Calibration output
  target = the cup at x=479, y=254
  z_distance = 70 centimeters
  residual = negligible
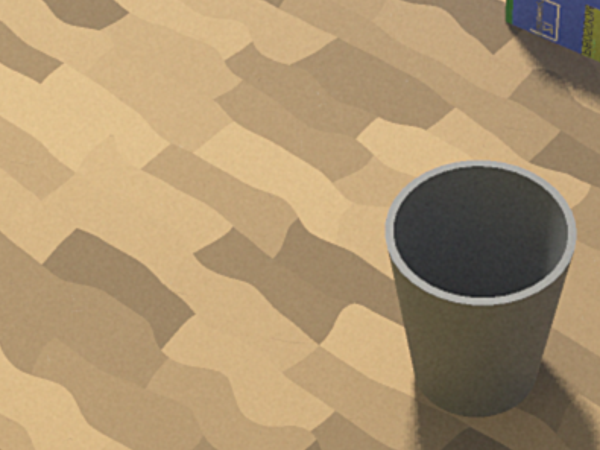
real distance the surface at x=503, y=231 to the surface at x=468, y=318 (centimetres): 6
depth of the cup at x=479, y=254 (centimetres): 70
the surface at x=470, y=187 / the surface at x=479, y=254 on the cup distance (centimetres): 3
